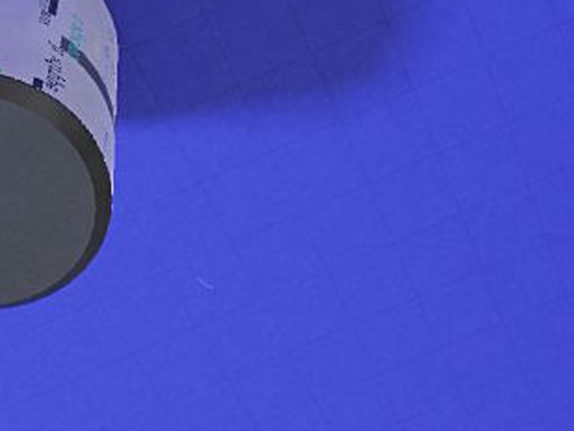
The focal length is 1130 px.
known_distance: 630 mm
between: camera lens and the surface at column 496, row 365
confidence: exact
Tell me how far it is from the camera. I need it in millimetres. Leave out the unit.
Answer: 630
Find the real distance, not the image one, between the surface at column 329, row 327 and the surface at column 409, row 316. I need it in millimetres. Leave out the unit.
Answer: 44
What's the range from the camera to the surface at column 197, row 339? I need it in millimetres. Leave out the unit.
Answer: 599
